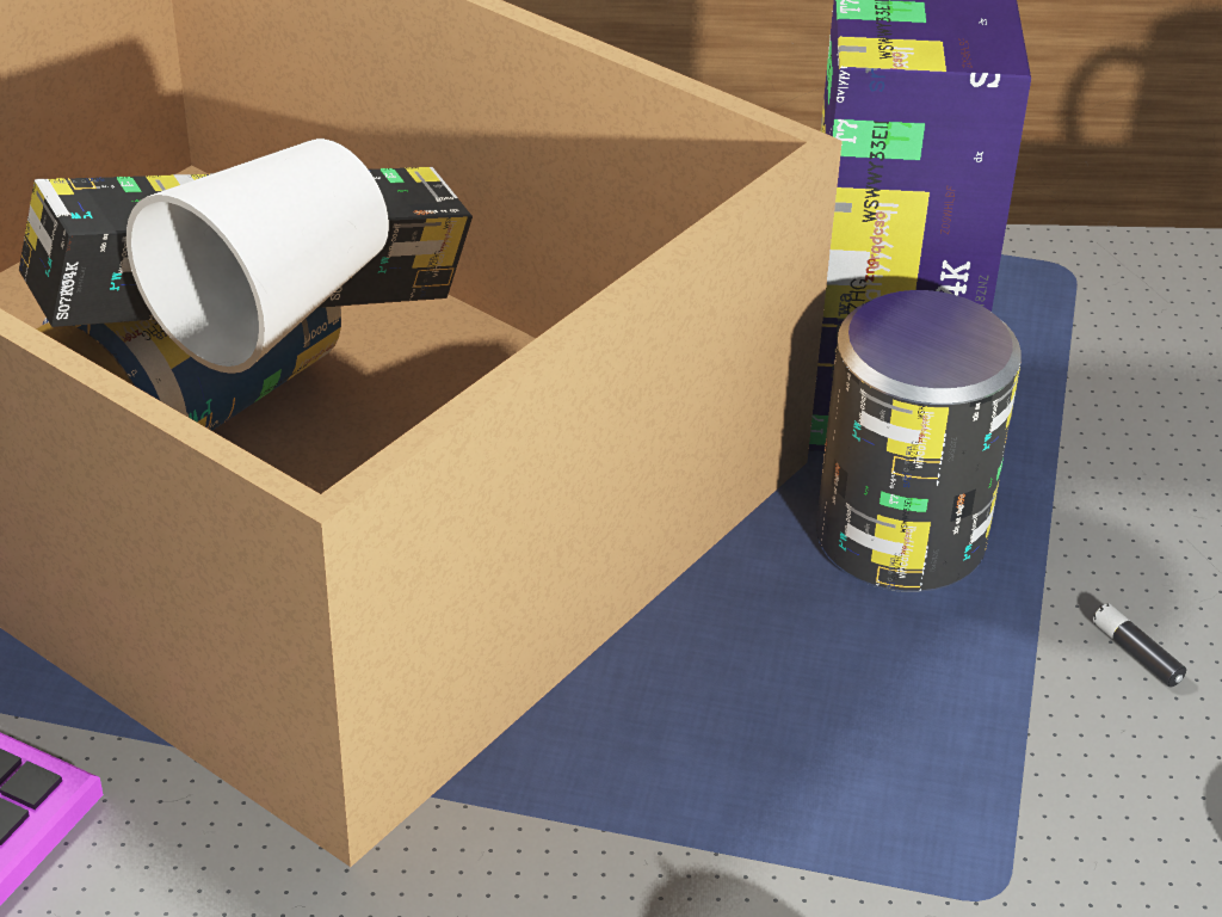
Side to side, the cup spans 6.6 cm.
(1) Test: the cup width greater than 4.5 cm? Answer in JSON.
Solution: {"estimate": true}
